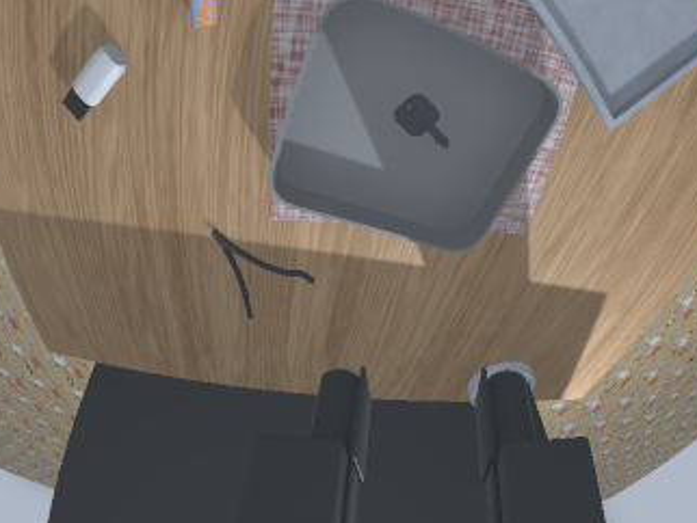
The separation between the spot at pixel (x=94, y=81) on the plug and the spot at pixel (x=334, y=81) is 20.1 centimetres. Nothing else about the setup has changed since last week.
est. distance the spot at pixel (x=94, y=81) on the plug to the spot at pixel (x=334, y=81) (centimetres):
20.1
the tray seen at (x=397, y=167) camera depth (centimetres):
33.8
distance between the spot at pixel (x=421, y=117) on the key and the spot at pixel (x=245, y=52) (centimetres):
15.1
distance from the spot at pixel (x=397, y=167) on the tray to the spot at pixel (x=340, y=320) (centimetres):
20.6
